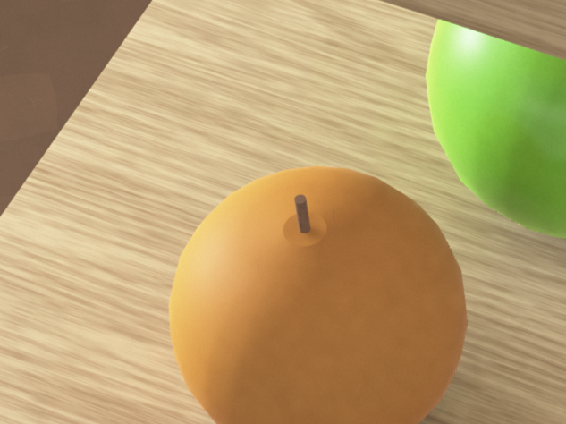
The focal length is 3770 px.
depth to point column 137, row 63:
91.9 cm
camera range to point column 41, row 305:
87.5 cm
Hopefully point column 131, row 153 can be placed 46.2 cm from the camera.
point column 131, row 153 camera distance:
90.1 cm
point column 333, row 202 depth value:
80.9 cm
